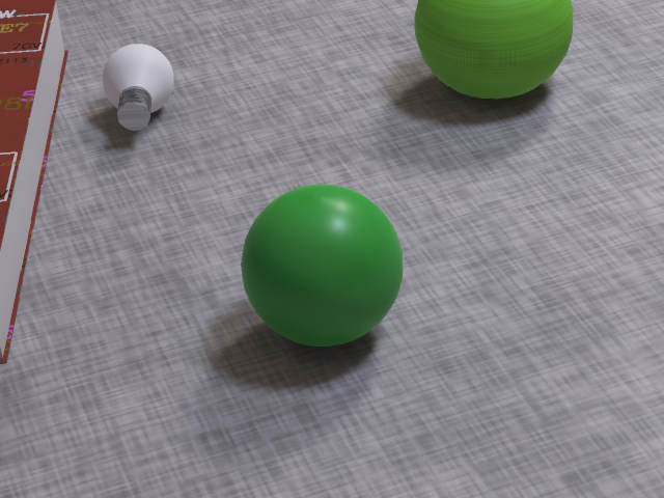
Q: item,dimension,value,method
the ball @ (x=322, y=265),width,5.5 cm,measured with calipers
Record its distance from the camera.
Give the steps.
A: True span = 5.5 cm (as stated)
Edge pixels: (245, 291), (397, 240)
Span in pixels = sqrt((397 - 245)^2 + (291 - 240)^2) = 160 px
Focal length: about 1740 px
Distance from the camera = focal length * true span / span in pixels = 1740 * 5.5 / 160 = 59.8 cm
